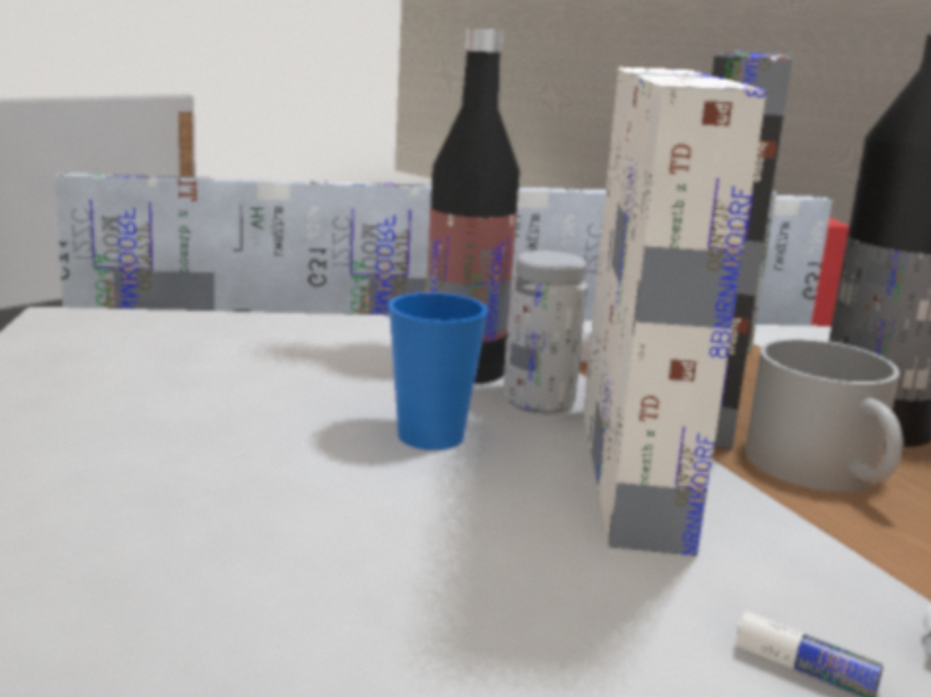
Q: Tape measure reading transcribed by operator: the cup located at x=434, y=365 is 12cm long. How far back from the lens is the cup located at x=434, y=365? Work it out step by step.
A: Real span = 12.0 cm, as given
Endpoints: (438, 292), (438, 449)
Span in pixels = 449 - 292 = 157 px
Focal length ~ 930 px
Depth = focal length * real span / span in pixels = 930 * 12.0 / 157 = 71.1 cm
